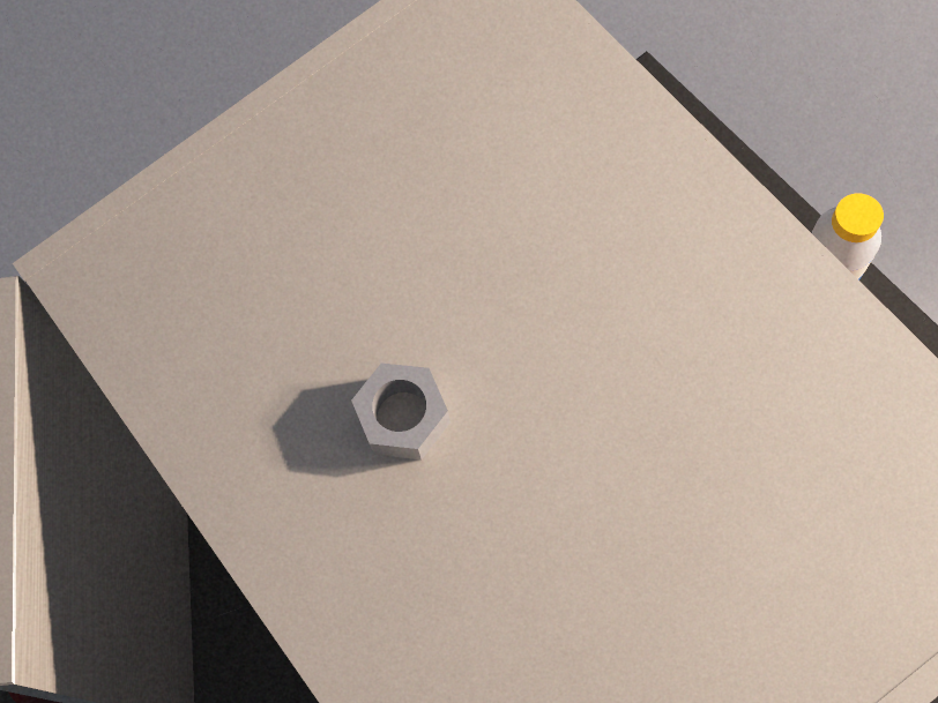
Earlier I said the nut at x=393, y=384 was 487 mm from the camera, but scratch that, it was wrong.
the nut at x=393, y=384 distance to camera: 604 mm
